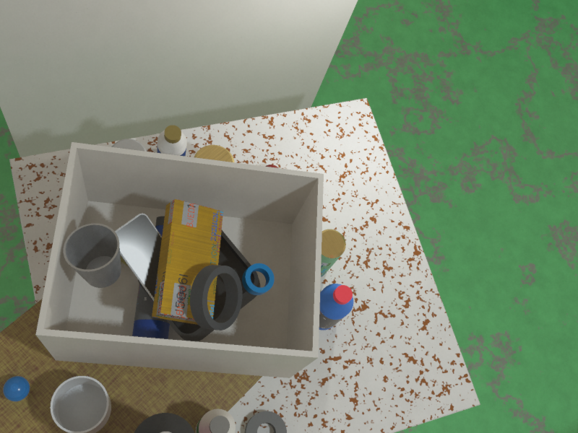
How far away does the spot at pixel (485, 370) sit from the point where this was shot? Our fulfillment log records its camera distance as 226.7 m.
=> I think there's been a mix-up: it looks like 226.7 cm, not 226.7 m.
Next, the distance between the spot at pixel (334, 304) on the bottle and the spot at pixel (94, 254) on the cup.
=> Approx. 39.9 cm.
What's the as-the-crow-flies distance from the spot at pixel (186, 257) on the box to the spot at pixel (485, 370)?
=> Approx. 153.5 cm.
